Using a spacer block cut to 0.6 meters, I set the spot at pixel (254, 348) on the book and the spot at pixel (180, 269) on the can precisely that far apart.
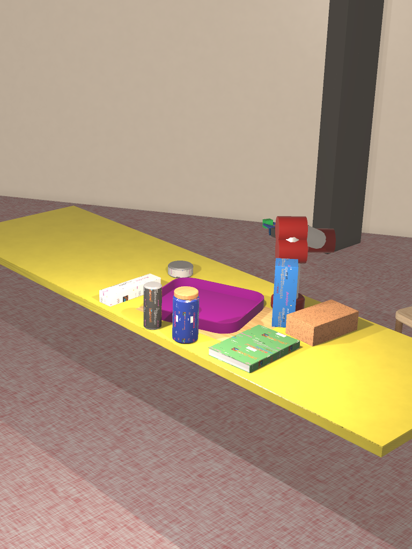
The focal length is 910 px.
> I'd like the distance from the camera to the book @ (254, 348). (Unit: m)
2.49 meters
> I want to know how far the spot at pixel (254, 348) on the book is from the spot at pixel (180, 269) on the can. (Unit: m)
0.6 meters
